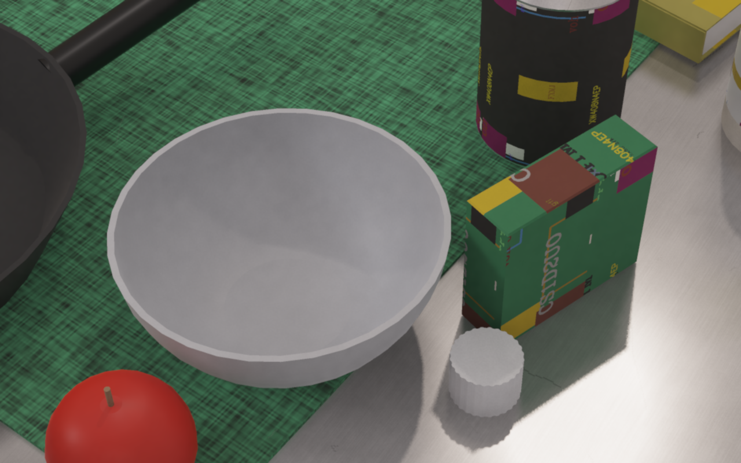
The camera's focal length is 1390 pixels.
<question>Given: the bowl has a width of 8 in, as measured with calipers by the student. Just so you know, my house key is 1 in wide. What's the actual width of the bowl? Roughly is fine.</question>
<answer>8 in</answer>
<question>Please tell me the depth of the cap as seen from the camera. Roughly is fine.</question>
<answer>33 in</answer>
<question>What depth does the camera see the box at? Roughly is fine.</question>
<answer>33 in</answer>
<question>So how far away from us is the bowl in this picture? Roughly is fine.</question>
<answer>37 in</answer>
